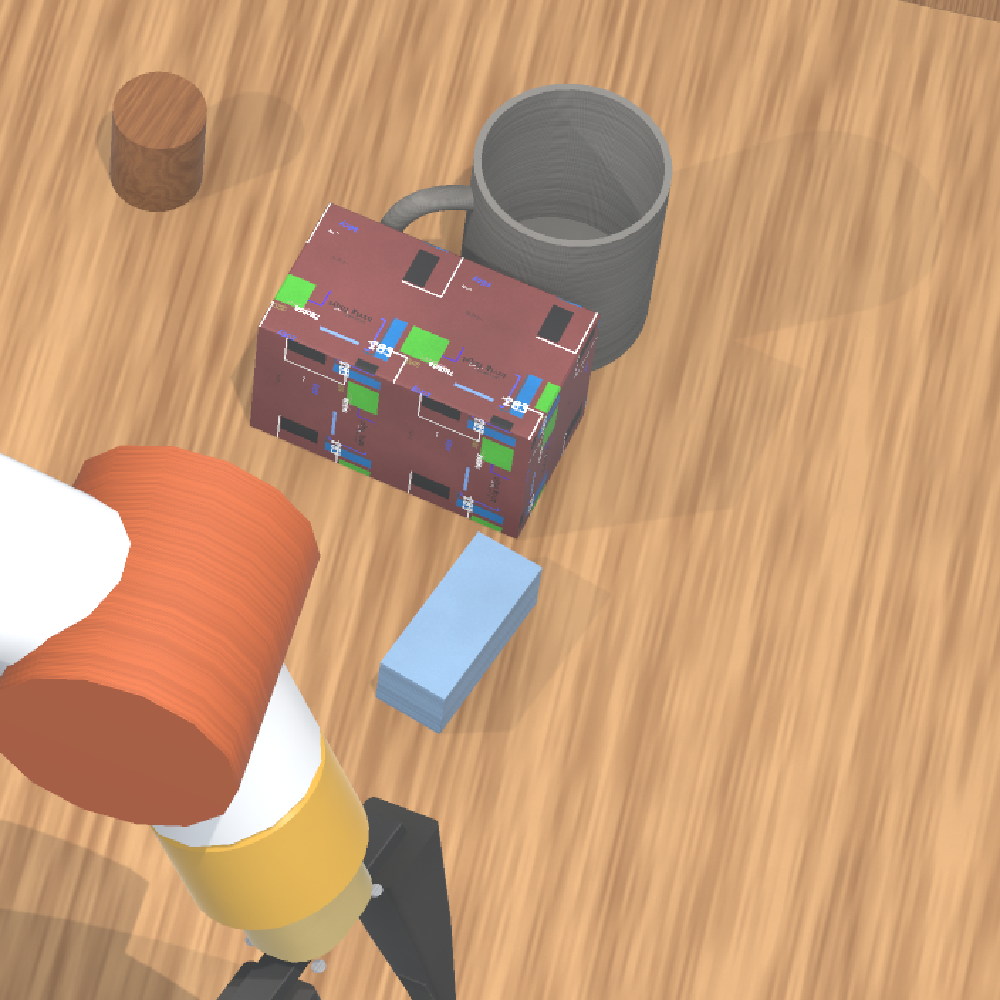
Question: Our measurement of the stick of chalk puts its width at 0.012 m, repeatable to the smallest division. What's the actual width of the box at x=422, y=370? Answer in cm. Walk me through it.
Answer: Depth ≈ 240.9 cm
Edge pixels: (270, 304), (572, 432)
Apparent size = √((572 − 270)² + (432 − 304)²) = 328 px
Focal length ≈ 6150 px
Actual size = depth × apparent size / focal length = 240.9 × 328 / 6150 = 12.8 cm
